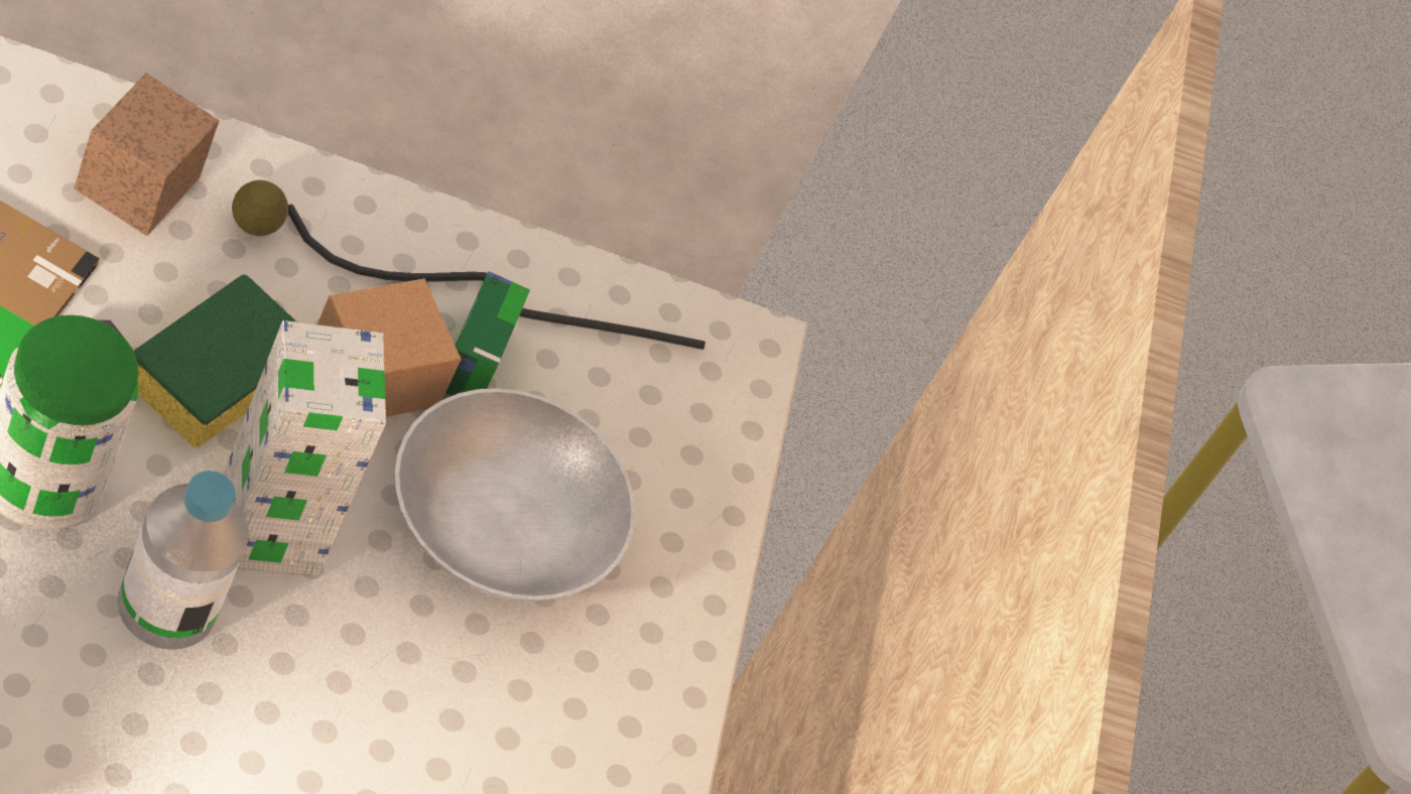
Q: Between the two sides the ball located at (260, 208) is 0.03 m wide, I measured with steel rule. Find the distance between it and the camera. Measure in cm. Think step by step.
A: True size ≈ 3.0 cm (as stated)
Edges: (232, 208), (287, 208)
Size in the image = 287 - 232 = 55 px
Focal length ≈ 3560 px
Depth = focal length · true size / size in the image = 3560 · 3.0 / 55 = 194.2 cm
